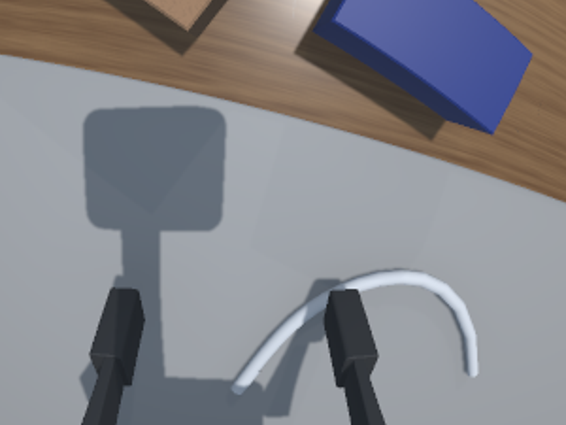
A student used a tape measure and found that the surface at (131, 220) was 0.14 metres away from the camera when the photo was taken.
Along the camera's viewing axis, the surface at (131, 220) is 0.14 metres out.
